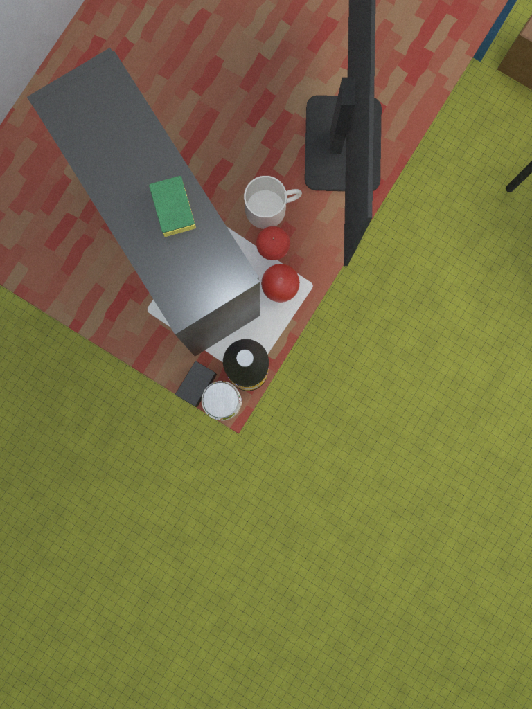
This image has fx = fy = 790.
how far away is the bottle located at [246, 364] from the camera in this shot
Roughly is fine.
1.4 m
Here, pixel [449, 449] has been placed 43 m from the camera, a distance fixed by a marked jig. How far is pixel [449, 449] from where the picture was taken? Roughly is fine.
About 2.6 m, going by the photo. Is 43 m a typo?
